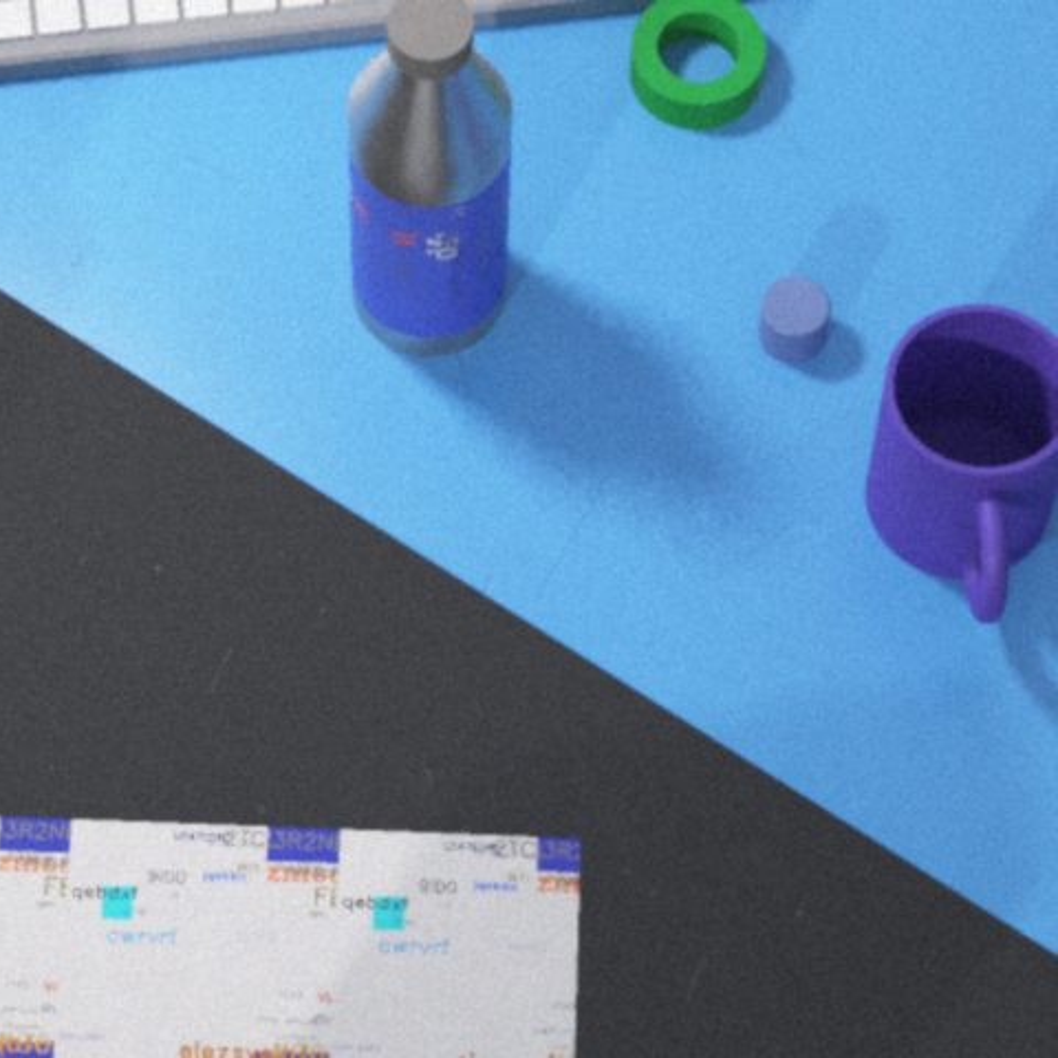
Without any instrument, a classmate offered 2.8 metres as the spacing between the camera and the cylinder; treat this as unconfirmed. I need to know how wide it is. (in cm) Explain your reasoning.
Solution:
Distance from the camera ≈ 177.7 cm
Edges: (762, 315), (827, 323)
Apparent size = √((827 - 762)² + (323 - 315)²) = 65 px
Focal length ≈ 4770 px
Real size = distance from the camera · apparent size / focal length = 177.7 · 65 / 4770 = 2.4 cm
